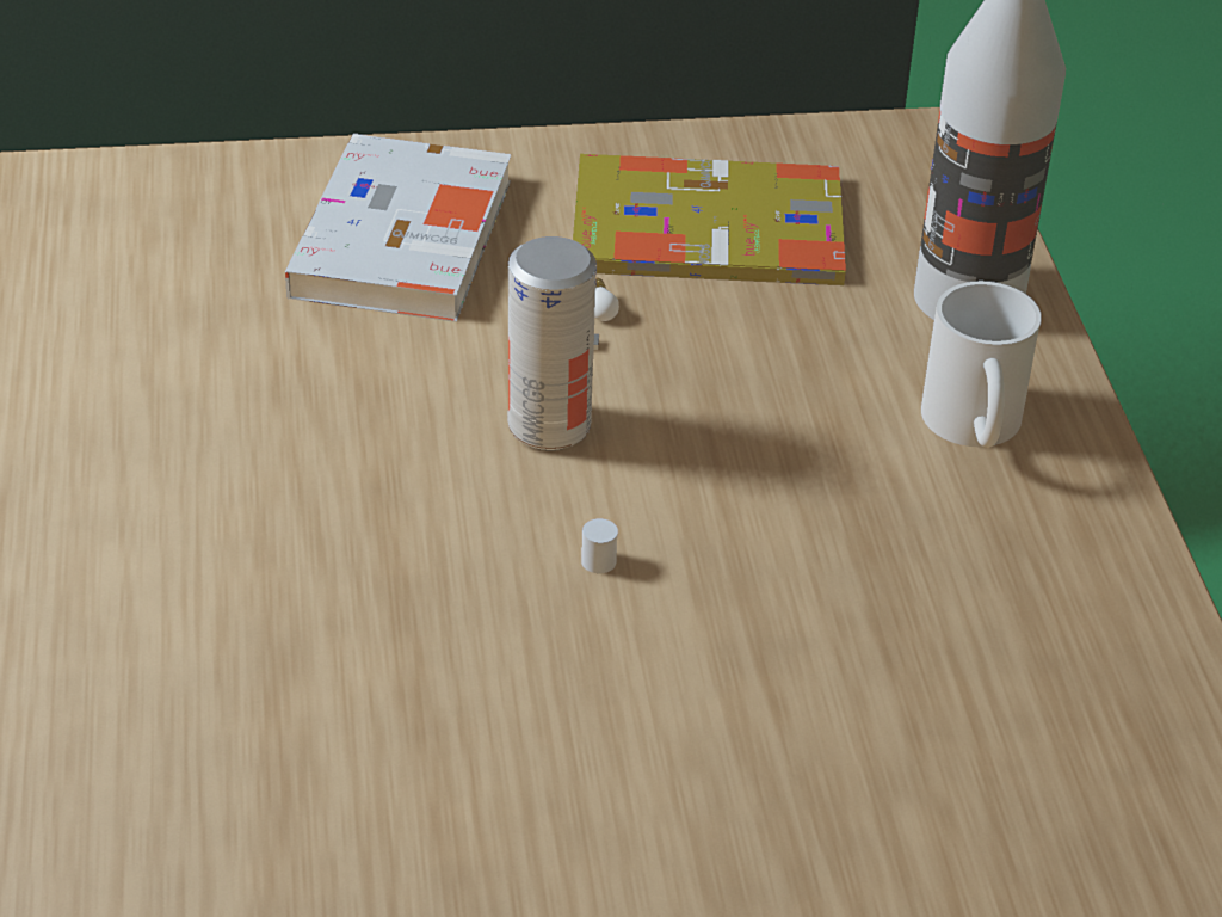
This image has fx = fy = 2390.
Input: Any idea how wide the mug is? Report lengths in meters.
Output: 0.06
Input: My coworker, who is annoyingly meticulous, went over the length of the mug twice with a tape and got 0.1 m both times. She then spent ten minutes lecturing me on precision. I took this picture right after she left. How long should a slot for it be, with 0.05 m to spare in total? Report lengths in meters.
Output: 0.15
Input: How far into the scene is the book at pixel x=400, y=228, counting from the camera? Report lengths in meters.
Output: 1.58
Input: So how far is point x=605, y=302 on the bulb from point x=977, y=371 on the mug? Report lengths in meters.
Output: 0.25
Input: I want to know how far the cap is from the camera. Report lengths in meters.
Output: 1.35
